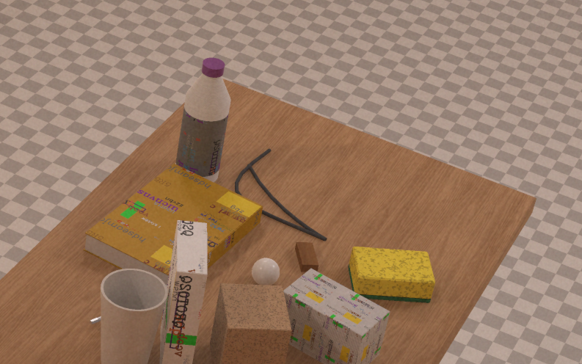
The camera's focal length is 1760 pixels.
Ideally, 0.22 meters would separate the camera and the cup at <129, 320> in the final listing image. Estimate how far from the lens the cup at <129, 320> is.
2.03 meters or so.
